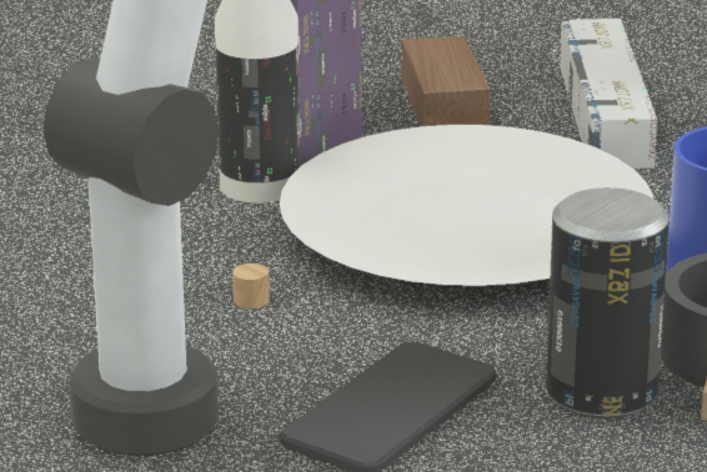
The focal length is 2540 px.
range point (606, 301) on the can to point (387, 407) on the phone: 0.5 feet.
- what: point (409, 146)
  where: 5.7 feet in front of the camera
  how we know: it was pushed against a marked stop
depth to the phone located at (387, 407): 4.7 feet.
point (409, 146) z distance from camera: 5.7 feet.
